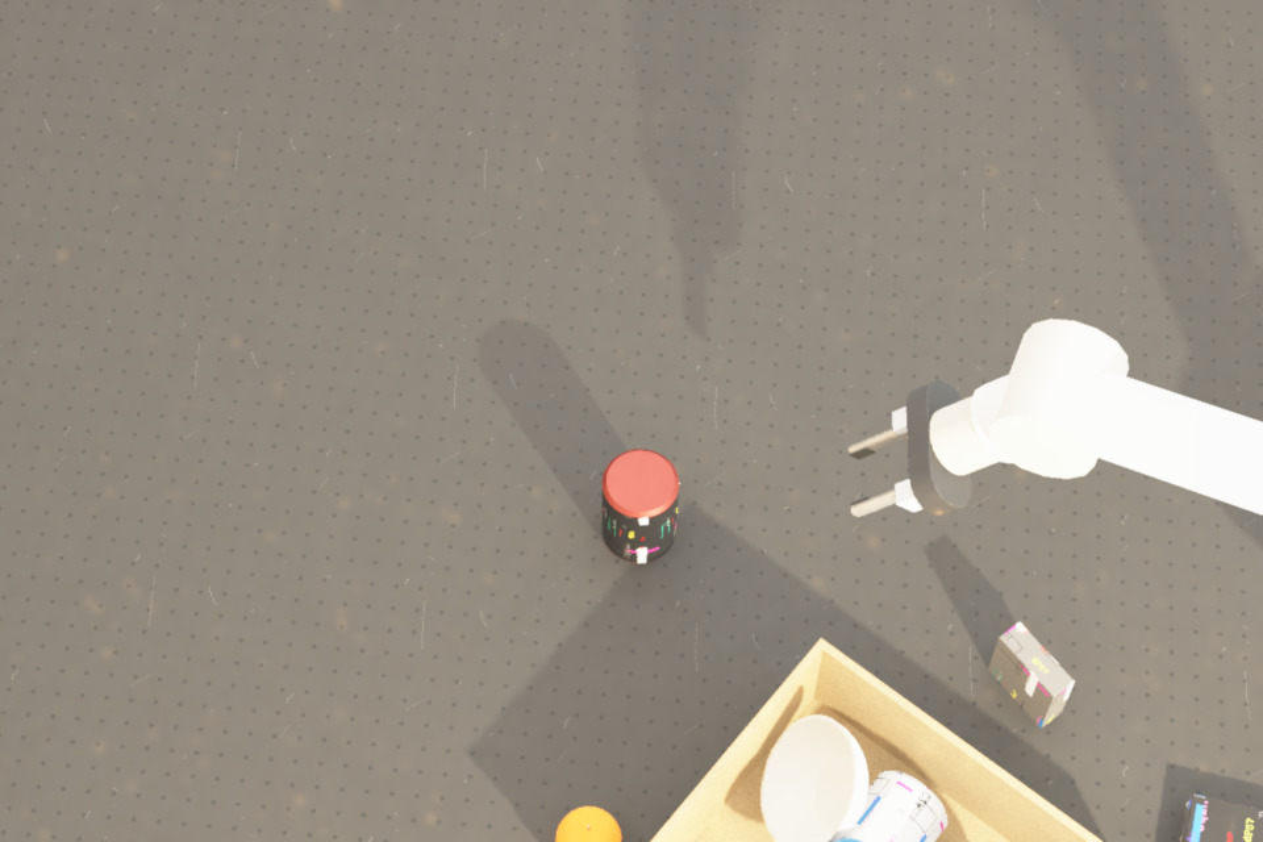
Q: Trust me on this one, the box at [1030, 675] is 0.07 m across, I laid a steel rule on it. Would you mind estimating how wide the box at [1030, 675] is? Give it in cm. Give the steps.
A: Physical size = 7.0 cm (your figure)
Answer: 7.0 cm
